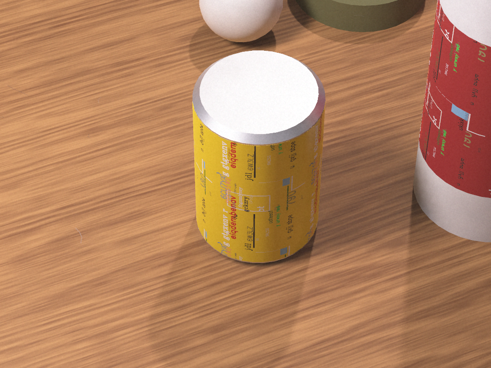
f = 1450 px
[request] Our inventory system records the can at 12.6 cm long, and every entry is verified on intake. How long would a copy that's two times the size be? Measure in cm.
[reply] 25.2 cm
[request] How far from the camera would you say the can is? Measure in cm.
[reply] ~78.9 cm
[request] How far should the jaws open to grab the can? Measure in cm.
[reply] ~7.2 cm
